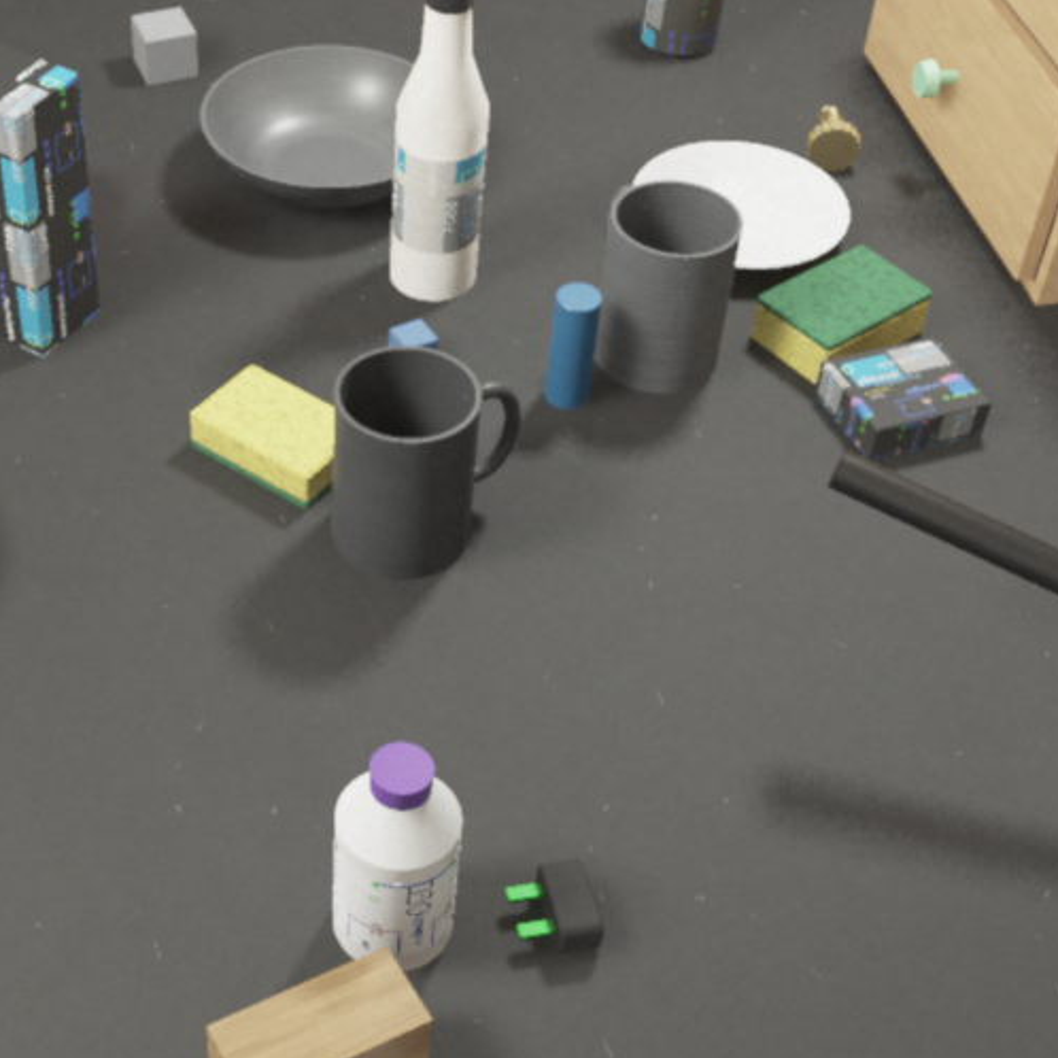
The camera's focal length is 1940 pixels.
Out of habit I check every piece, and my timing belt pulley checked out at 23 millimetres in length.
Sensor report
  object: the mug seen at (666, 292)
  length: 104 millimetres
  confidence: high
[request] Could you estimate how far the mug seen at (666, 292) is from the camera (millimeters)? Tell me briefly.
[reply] The camera is 933 mm from the mug seen at (666, 292).
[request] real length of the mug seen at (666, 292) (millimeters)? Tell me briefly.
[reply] 104 mm end to end.
